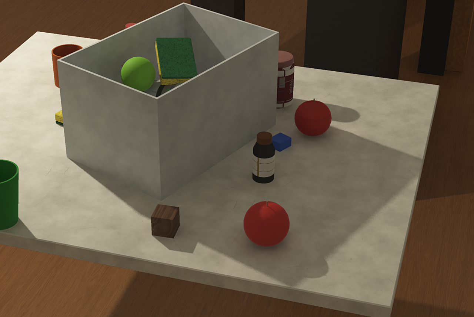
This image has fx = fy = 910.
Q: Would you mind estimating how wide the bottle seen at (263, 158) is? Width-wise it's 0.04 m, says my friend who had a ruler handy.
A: 0.04 m
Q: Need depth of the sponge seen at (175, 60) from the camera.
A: 1.76 m
